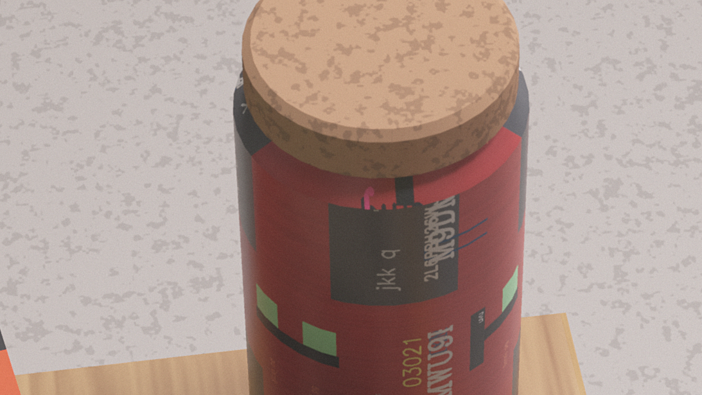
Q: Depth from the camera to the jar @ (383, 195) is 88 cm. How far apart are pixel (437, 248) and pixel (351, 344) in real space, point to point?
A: 4.8 cm
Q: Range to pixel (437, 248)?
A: 89.7 cm
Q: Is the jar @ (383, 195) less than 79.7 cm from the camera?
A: Nope
